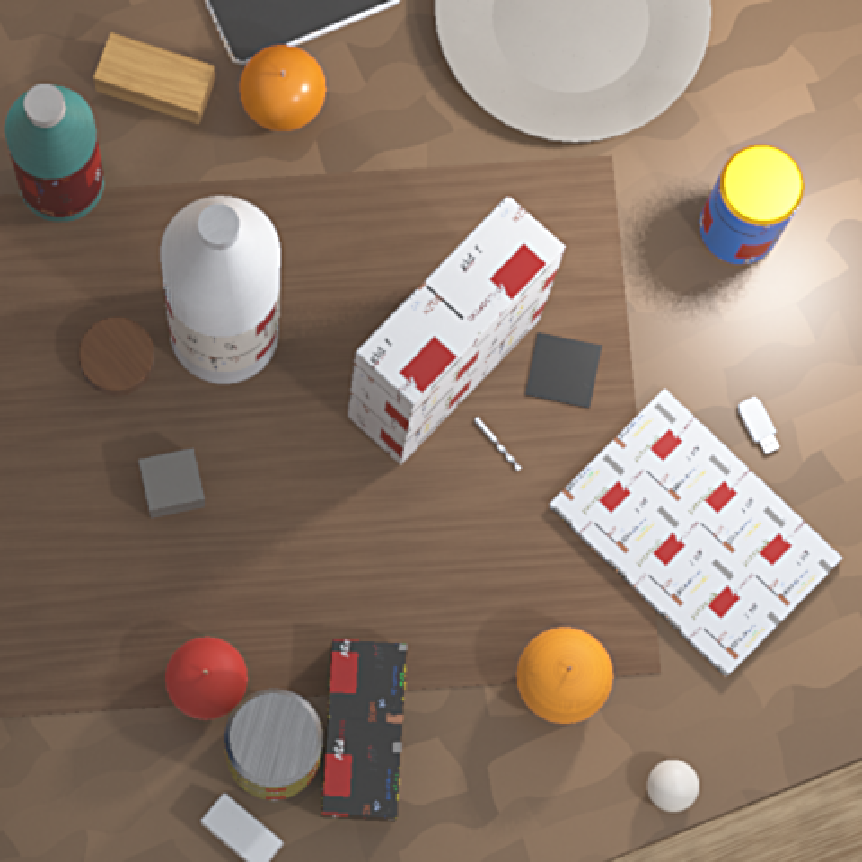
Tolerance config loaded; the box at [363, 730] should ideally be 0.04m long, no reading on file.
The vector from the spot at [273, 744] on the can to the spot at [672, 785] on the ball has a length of 0.32m.
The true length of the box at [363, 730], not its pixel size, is 0.14m.
